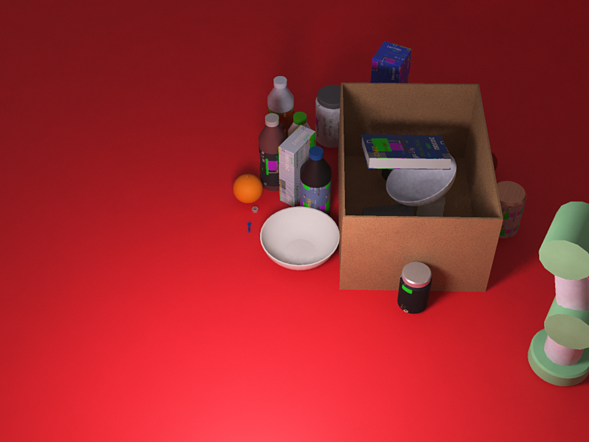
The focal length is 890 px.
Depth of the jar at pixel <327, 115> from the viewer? 205 centimeters
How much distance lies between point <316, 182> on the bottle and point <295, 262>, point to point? 18 centimeters
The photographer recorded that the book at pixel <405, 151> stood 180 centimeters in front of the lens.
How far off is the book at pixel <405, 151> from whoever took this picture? 180 centimeters
